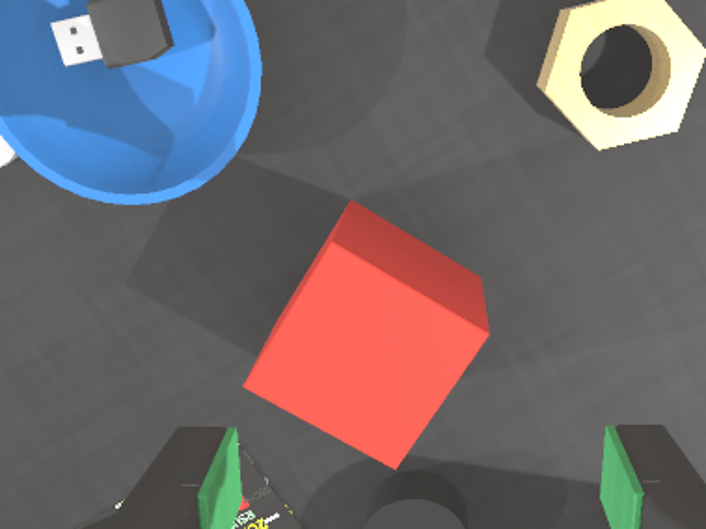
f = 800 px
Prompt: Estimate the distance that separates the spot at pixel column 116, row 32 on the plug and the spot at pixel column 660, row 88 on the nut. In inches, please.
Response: Roughly 5.9 in in a straight line.

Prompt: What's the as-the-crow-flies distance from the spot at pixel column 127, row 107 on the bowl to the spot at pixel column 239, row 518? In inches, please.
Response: Around 5.7 in.

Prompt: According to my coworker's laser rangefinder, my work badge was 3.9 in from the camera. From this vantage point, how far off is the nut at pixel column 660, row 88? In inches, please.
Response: Somewhere near 8.5 in.

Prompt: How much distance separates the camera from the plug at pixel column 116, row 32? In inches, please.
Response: Around 9 in.

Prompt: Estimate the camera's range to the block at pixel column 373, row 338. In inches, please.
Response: Estimated at 8.3 in.

